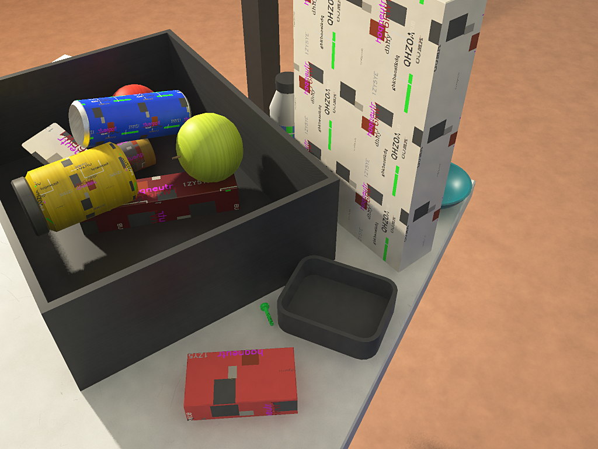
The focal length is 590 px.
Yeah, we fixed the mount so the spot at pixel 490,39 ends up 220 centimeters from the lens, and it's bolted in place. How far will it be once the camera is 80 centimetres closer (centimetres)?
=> 140 centimetres
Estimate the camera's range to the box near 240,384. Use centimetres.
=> 39.9 centimetres
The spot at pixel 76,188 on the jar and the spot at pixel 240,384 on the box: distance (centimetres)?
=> 20.5 centimetres
